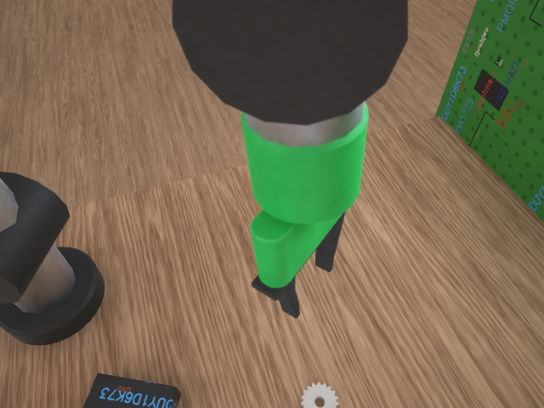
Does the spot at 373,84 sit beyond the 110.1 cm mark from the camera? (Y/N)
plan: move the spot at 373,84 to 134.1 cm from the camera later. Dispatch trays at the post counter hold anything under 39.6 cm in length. N
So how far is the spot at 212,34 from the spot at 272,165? 8.5 cm
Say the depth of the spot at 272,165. 23 cm
